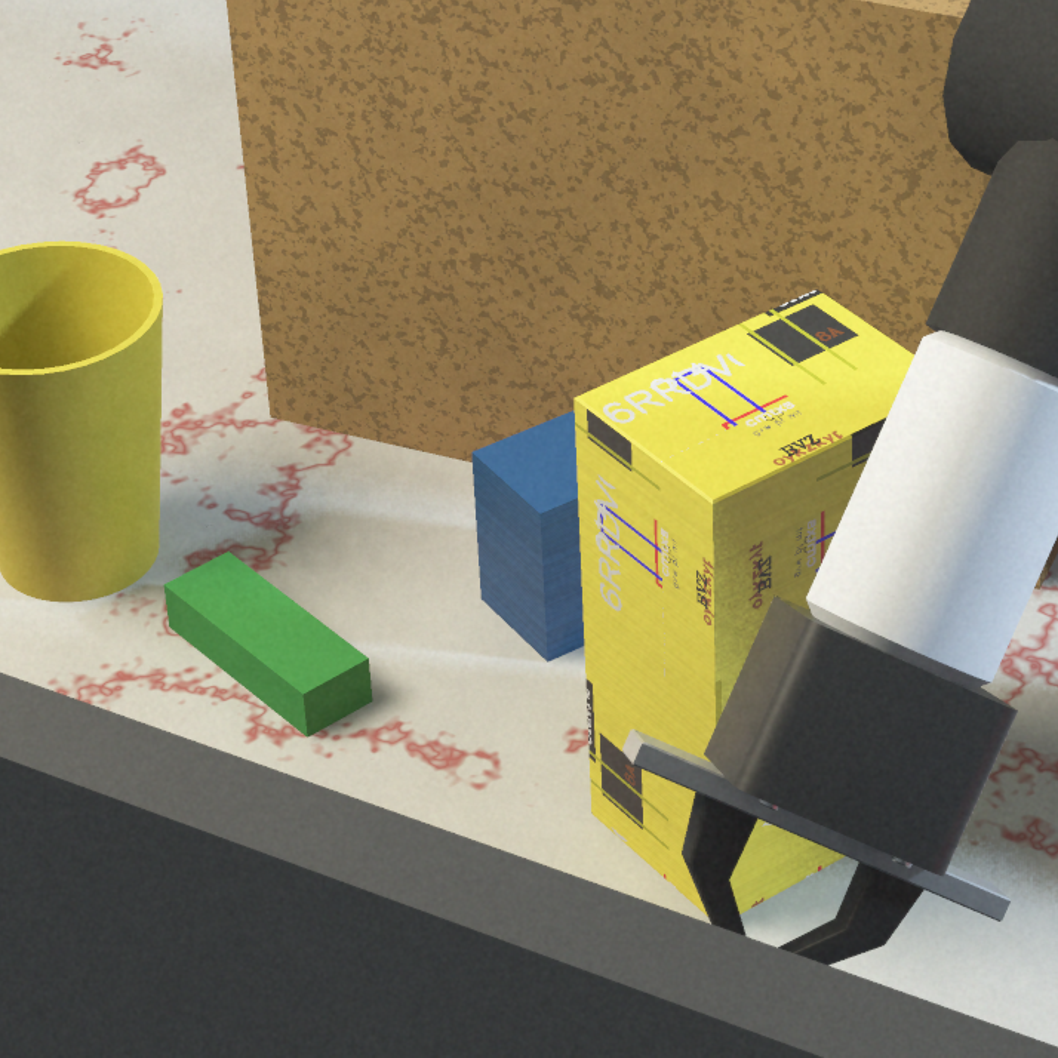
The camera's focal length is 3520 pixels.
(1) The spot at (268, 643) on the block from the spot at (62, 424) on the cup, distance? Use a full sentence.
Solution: The straight-line distance between the spot at (268, 643) on the block and the spot at (62, 424) on the cup is 100 mm.
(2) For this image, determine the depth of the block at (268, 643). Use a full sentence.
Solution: Measured from the camera, the block at (268, 643) is 1181 mm away.
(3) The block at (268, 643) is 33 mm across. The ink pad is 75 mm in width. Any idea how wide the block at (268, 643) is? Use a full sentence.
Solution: The block at (268, 643) measures 33 mm across.
